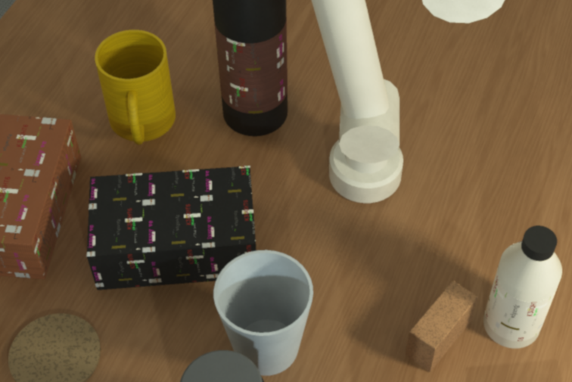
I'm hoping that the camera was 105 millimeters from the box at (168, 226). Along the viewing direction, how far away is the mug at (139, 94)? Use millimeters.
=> 1107 millimeters
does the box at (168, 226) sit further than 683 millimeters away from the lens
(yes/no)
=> yes
